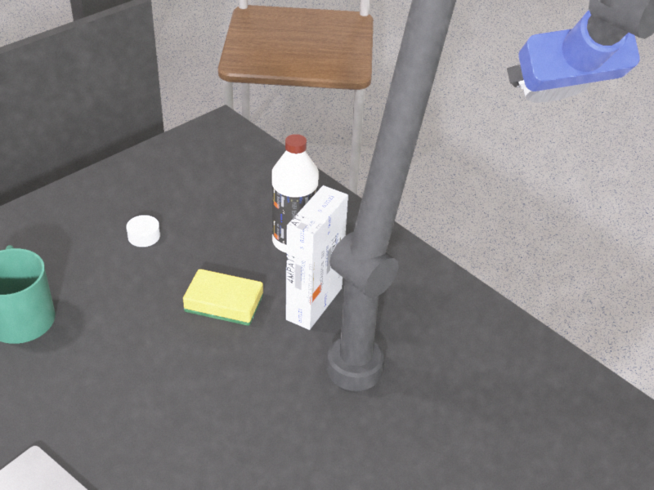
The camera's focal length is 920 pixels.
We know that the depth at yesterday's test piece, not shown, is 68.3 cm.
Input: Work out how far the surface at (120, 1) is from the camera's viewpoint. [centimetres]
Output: Its depth is about 335.9 cm.
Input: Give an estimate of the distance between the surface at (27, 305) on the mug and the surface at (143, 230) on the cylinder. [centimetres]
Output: ~23.8 cm
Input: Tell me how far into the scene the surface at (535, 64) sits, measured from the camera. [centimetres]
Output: Maybe 107.7 cm.
